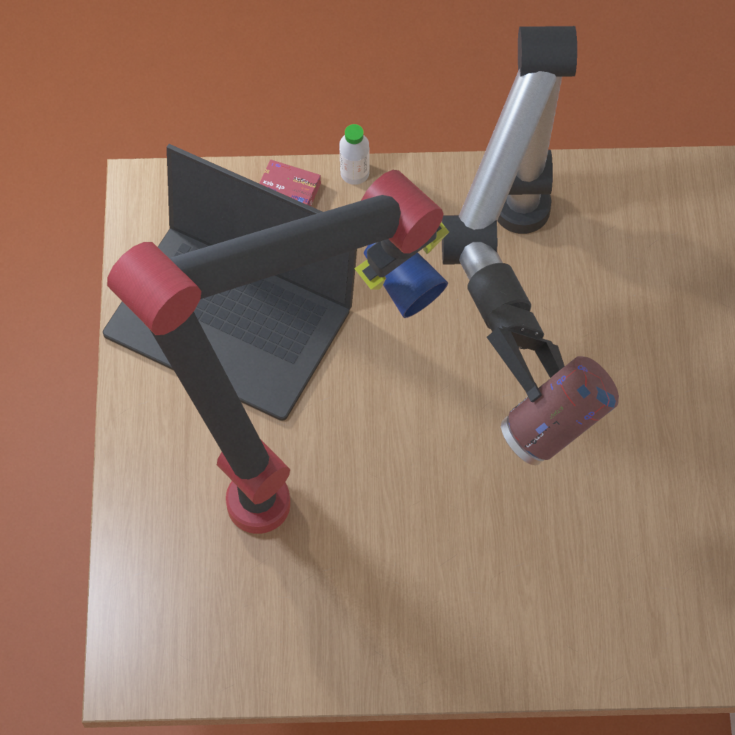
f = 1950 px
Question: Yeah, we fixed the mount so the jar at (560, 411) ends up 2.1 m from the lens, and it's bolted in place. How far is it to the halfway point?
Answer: 1.05 m

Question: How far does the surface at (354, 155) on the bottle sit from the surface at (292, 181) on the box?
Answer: about 0.1 m

